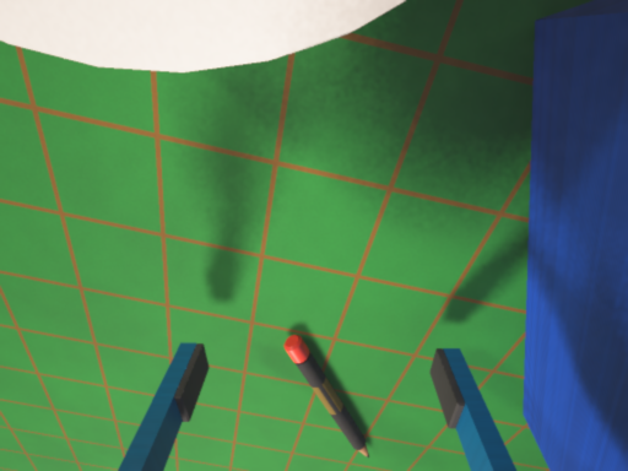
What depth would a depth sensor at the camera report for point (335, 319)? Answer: 118 millimeters.
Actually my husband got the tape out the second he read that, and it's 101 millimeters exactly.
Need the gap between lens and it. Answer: 101 millimeters.
